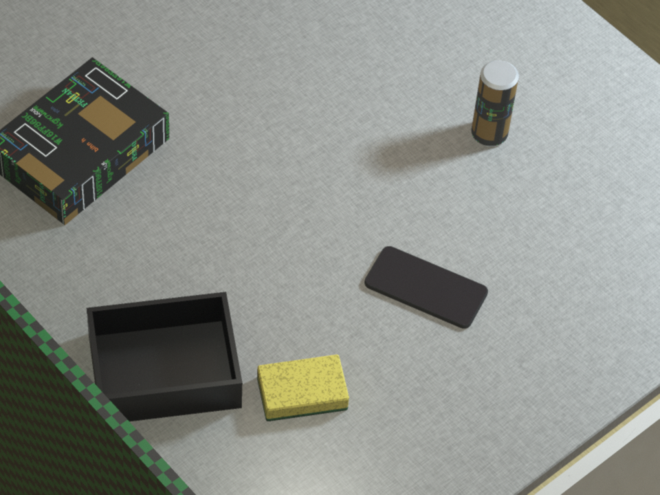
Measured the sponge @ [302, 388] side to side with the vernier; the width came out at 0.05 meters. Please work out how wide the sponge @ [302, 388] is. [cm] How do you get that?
Physical size = 5.0 cm (your figure)
There's nothing to calculate: the width is 5.0 cm.
